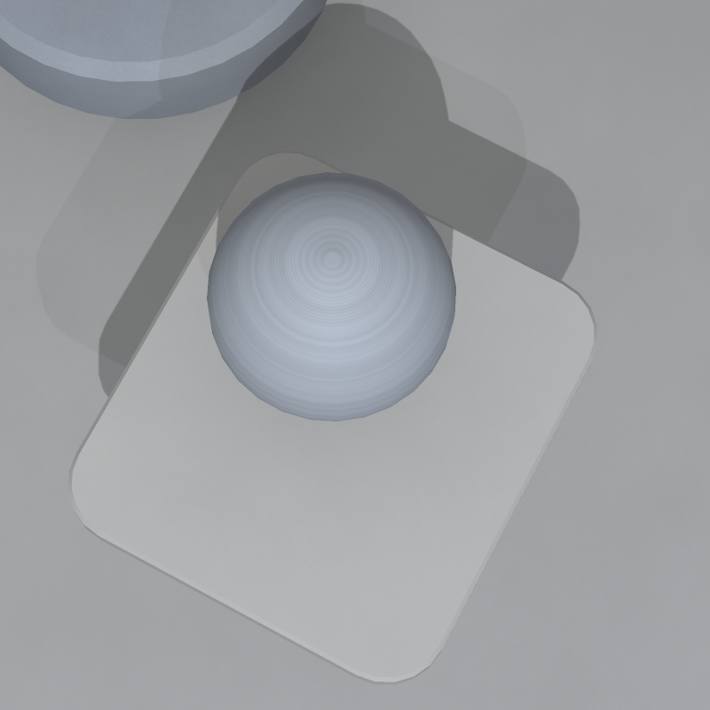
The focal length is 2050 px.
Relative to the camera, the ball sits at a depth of 17.3 inches.
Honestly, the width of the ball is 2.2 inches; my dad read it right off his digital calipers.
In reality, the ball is 2.2 inches wide.
